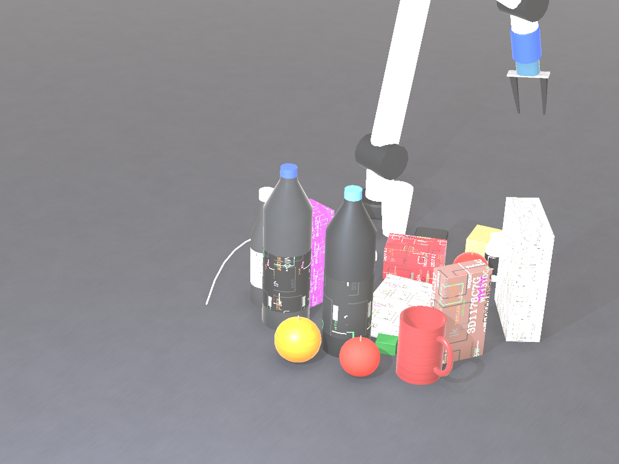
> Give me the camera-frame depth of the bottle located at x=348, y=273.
195cm
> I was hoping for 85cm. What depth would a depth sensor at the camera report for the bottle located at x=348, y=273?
195cm
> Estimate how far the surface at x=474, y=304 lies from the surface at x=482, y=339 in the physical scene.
8cm
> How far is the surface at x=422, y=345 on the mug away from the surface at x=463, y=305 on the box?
11cm
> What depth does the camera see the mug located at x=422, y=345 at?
193cm
